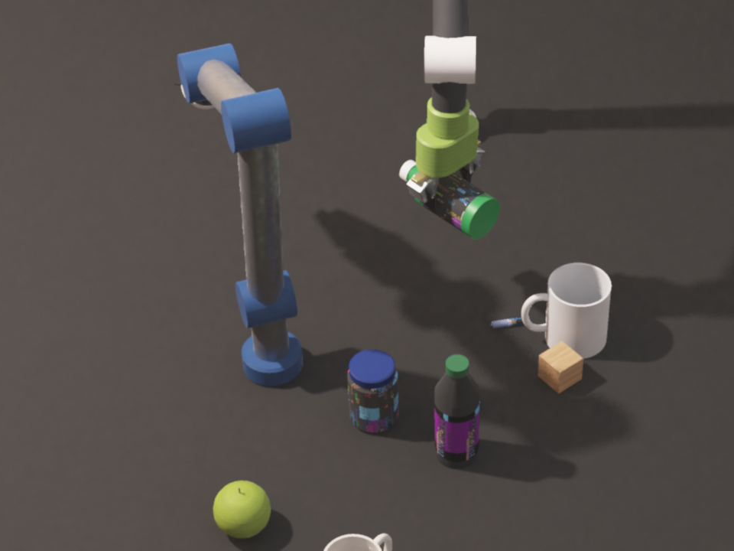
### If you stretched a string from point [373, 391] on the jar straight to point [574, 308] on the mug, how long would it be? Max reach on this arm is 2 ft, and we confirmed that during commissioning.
1 ft.

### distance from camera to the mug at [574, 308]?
7.8 ft.

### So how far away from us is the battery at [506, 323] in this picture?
8.2 ft.

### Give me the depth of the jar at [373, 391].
7.6 ft.

